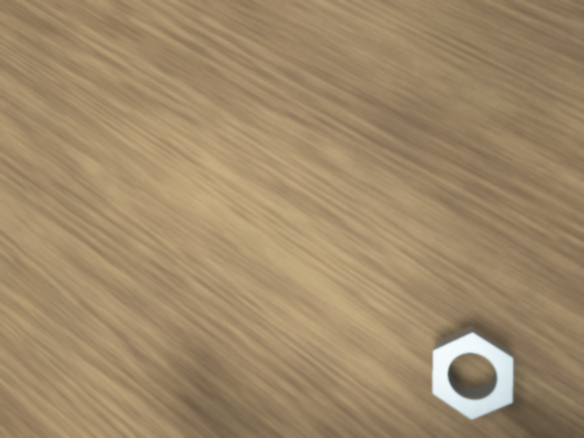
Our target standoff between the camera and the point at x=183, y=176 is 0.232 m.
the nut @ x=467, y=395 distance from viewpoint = 0.134 m.
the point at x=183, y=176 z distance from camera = 0.169 m.
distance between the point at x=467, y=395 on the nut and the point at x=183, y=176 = 0.108 m.
